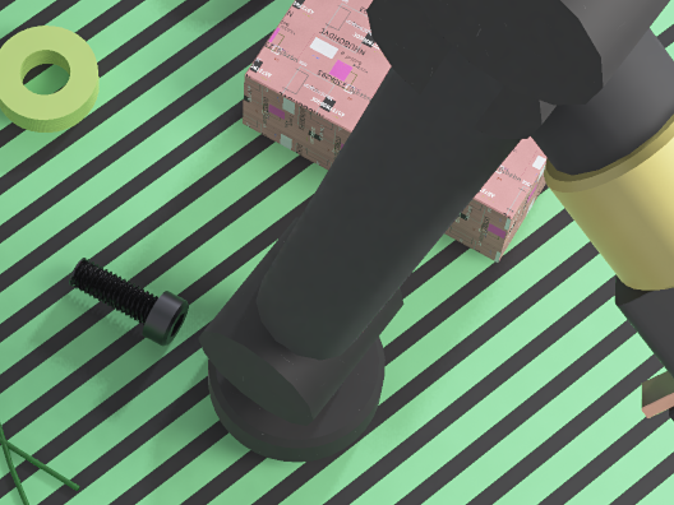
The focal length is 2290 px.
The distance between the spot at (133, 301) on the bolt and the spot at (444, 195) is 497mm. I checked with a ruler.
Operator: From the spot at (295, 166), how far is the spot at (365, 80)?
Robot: 96mm.
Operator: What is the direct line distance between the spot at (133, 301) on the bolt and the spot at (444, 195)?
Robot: 497mm.
